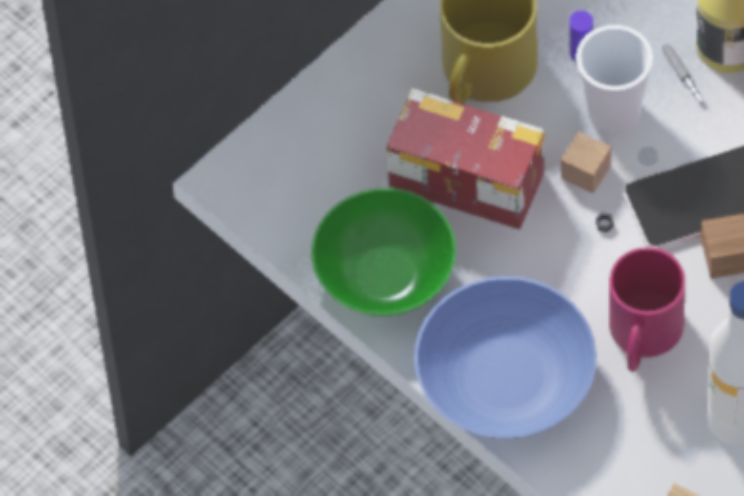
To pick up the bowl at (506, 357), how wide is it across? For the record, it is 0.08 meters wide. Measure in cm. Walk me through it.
Real span = 8.0 cm (your figure)
So the width is 8.0 cm.
